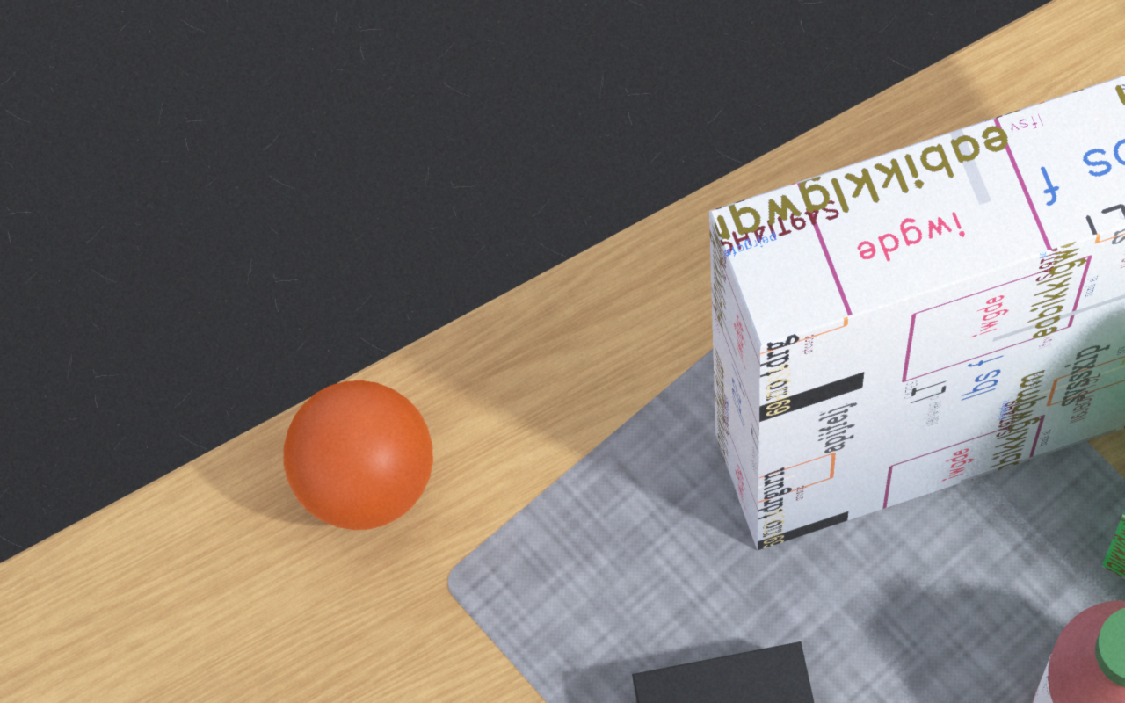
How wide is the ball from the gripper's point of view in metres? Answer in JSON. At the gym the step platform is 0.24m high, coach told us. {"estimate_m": 0.07}
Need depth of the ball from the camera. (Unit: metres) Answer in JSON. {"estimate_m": 1.32}
